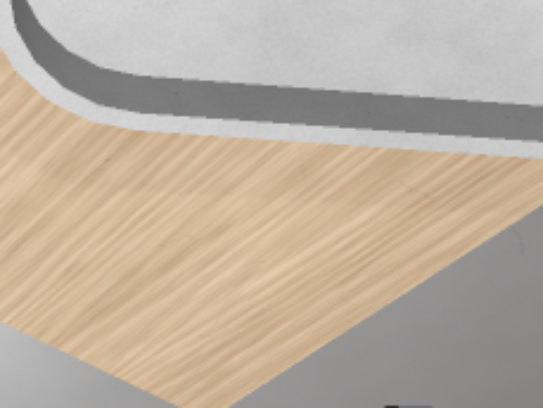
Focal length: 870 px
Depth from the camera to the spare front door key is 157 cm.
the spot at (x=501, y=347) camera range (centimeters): 29
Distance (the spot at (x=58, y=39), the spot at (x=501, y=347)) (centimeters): 18
